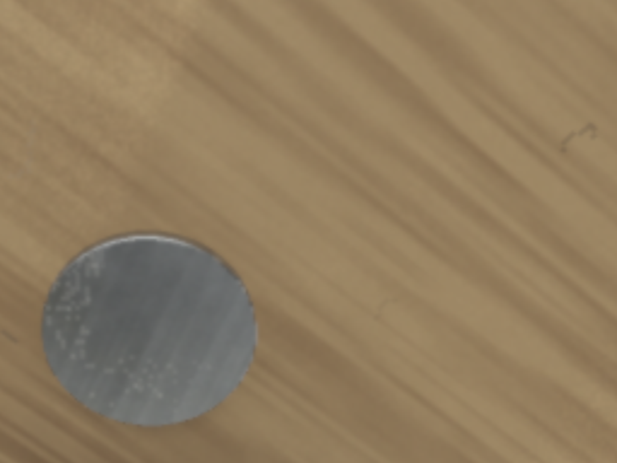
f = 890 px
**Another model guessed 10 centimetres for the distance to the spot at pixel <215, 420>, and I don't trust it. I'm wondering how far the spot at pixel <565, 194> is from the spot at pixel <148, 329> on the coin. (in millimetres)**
About 46 millimetres.

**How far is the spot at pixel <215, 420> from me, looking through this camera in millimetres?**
About 106 millimetres.

